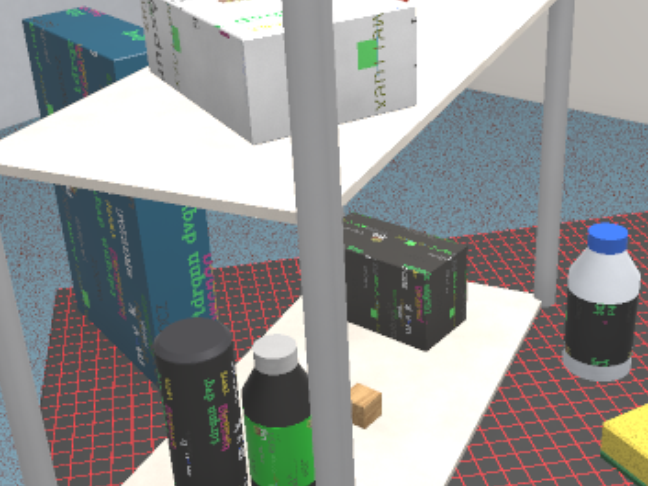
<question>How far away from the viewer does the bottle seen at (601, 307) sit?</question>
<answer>76.5 centimeters</answer>
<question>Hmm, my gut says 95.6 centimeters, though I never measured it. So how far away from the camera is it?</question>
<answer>76.5 centimeters</answer>
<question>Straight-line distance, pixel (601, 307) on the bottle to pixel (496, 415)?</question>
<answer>12 centimeters</answer>
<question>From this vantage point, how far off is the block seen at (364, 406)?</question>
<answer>73.3 centimeters</answer>
